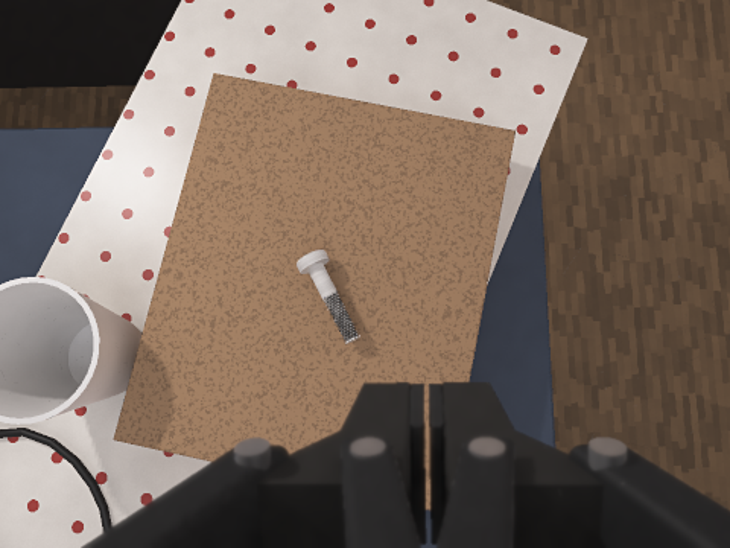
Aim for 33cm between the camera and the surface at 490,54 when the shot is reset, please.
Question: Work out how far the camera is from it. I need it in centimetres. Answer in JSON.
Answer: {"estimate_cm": 45.5}

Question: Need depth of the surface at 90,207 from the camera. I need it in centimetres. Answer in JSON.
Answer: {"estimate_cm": 45.2}

